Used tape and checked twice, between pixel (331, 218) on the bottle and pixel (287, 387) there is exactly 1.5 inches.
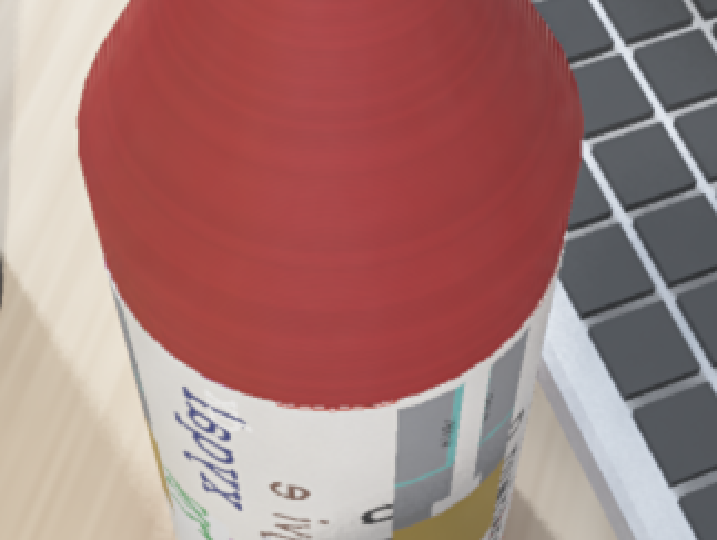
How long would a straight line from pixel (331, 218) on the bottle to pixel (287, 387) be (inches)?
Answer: Straight line: 1.5 inches.
